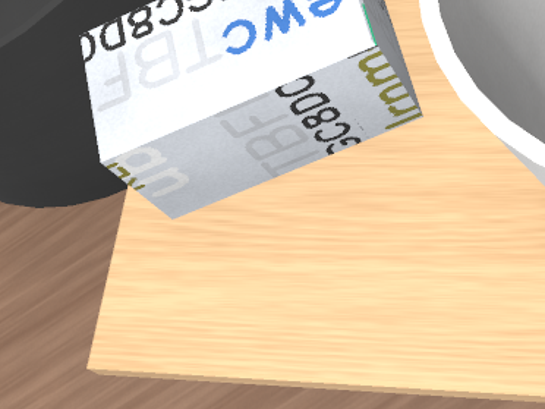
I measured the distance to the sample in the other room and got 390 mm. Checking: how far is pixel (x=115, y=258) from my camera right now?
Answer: about 314 mm
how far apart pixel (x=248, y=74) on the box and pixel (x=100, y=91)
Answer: about 39 mm
